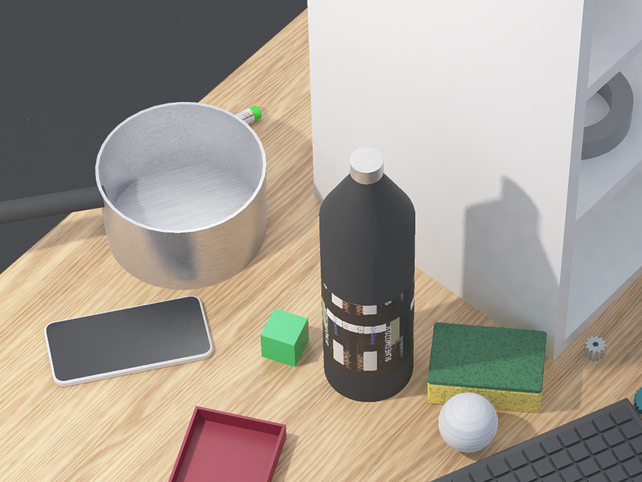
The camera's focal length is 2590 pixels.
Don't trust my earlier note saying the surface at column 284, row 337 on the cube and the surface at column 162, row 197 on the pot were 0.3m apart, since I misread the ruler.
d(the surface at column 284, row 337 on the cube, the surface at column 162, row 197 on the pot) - 0.24m
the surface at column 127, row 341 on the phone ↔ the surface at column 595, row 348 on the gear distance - 0.46m
